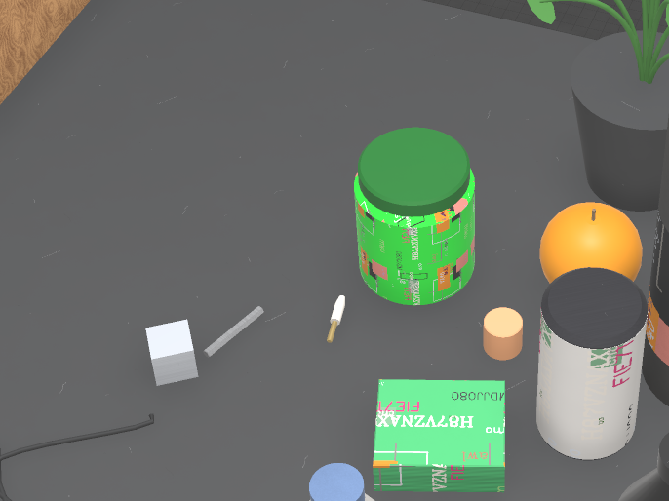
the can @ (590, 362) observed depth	100 cm.
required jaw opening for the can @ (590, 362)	6 cm.
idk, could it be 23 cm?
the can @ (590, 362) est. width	6 cm.
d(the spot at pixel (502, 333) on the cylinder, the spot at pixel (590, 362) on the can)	13 cm.
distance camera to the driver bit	115 cm.
